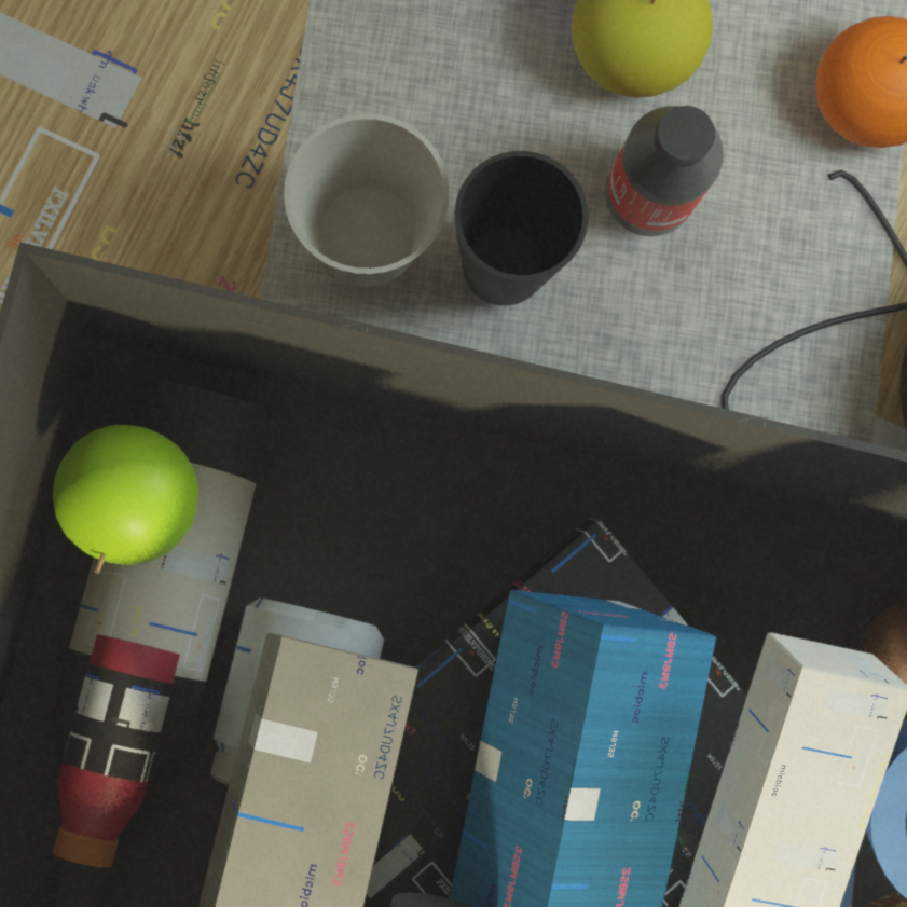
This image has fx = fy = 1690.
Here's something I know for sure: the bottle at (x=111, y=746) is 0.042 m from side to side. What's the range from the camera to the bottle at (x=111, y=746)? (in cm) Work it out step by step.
True size ≈ 4.2 cm (as stated)
Edge pixels: (68, 742), (151, 764)
Apparent size = √((151 − 68)² + (764 − 742)²) = 86 px
Depth = focal length × true size / apparent size = 1690 × 4.2 / 86 = 82.5 cm
